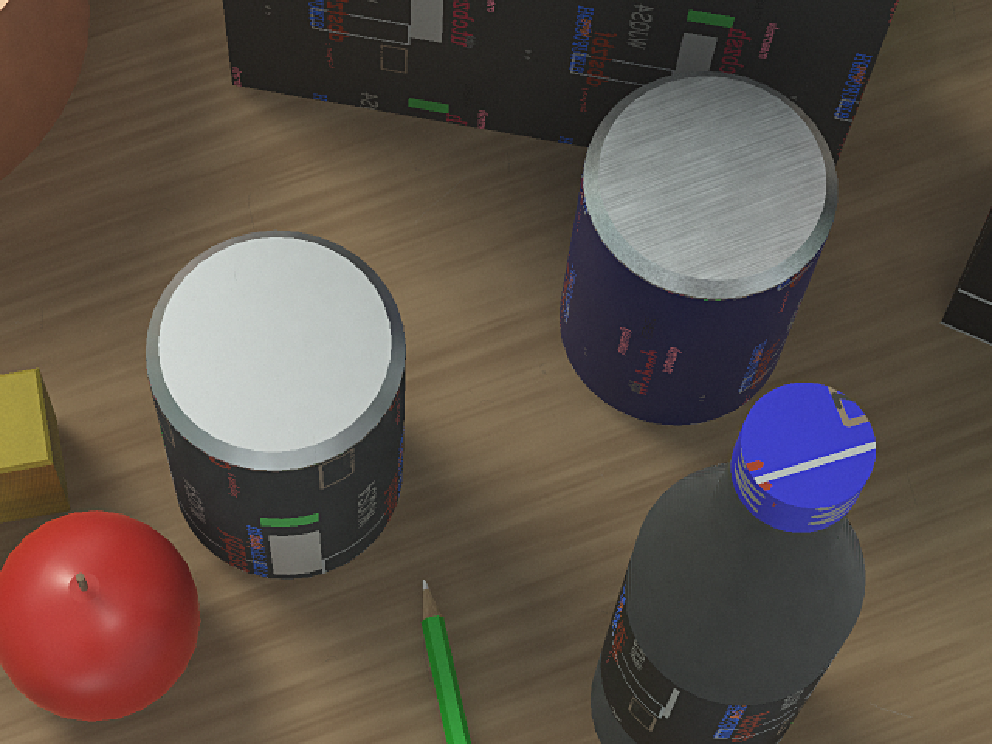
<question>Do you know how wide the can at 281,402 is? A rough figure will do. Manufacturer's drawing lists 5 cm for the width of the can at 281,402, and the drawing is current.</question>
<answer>5 cm</answer>
